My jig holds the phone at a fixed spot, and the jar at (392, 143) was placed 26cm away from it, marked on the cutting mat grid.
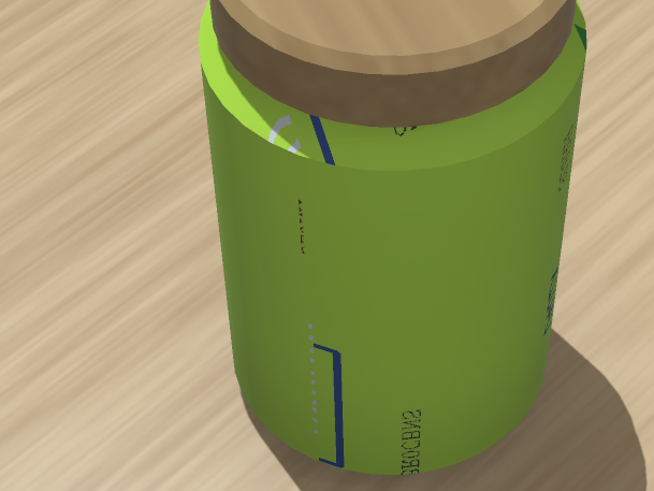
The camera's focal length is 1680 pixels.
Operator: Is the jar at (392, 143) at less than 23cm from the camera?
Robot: No.
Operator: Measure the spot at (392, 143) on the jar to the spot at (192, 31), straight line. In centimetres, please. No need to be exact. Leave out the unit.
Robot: 17
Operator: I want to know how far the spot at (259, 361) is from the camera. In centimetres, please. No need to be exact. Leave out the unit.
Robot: 32
